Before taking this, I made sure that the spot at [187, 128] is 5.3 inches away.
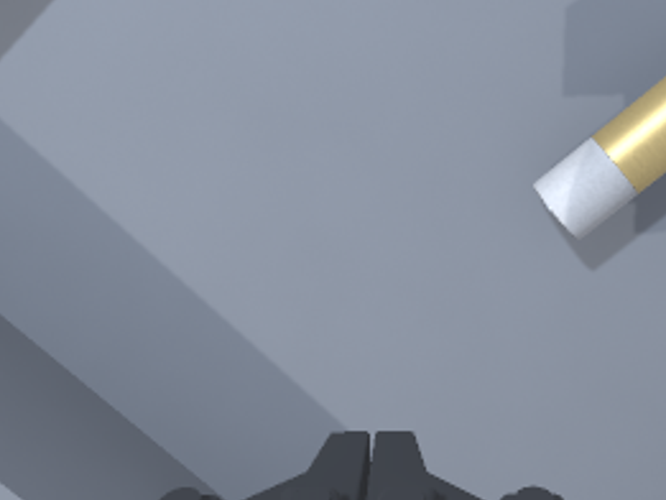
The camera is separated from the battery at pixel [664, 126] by 4.6 inches.
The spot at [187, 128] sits 5.3 inches from the camera.
